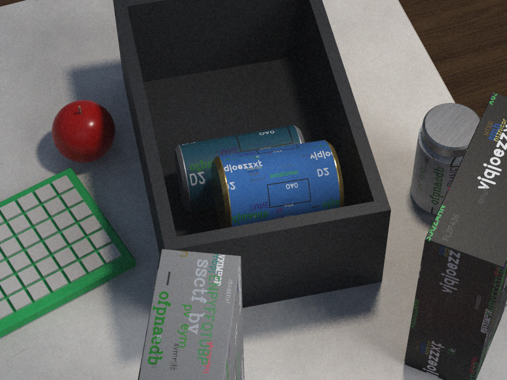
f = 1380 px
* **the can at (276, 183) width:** 0.06 metres
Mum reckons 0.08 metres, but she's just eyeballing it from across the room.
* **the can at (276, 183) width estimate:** 0.06 metres
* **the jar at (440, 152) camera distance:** 1.26 metres
